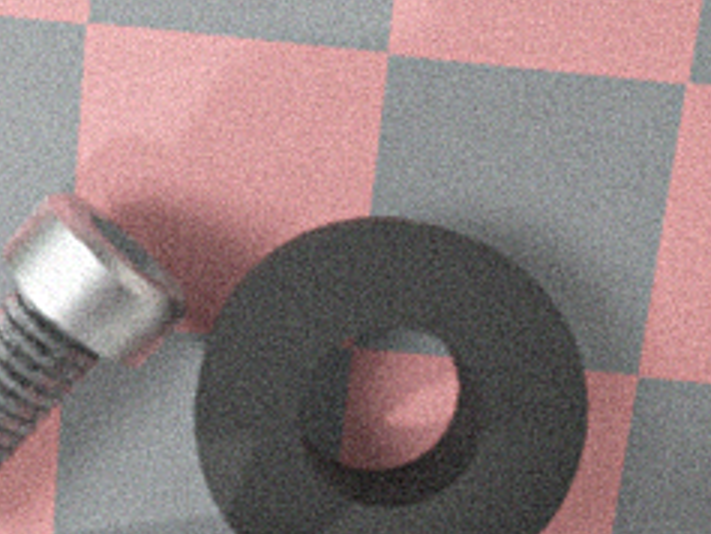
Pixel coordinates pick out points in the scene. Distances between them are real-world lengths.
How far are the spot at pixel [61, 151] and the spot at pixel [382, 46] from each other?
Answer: I get 2.5 inches.
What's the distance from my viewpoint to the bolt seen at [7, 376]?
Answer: Close to 5.2 inches.
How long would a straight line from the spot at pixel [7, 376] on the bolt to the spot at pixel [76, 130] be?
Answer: ~1.9 inches
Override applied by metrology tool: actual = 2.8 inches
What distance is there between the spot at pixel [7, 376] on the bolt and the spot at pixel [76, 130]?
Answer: I get 2.8 inches.
